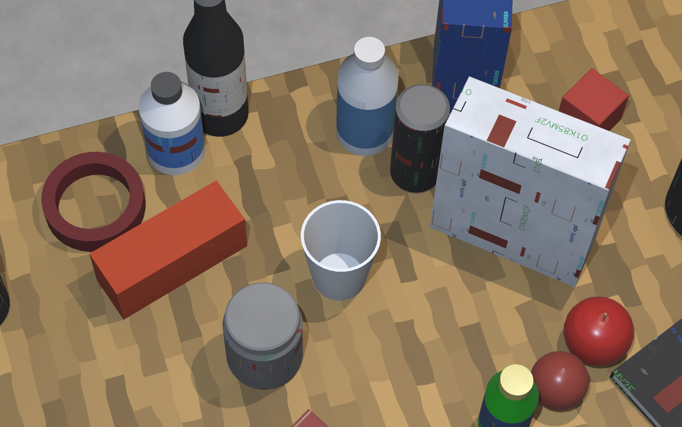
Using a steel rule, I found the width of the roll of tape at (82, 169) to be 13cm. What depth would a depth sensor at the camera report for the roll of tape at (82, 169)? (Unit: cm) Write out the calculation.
Actual size = 13.0 cm (as stated)
Opposite edges: (47, 224), (136, 172)
Apparent size = √((136 − 47)² + (224 − 172)²) = 103 px
Focal length ≈ 1550 px
Distance = focal length × actual size ÷ apparent size = 1550 × 13.0 ÷ 103 = 195.6 cm
